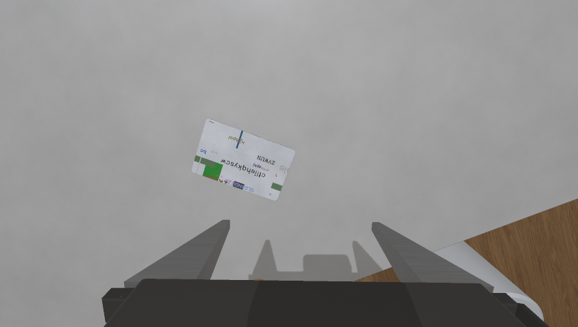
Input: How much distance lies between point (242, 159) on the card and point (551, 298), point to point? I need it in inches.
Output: 54 inches
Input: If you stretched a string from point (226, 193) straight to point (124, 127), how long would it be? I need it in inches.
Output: 4.3 inches
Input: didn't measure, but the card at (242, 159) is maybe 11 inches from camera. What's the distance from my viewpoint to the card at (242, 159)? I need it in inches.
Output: 10 inches
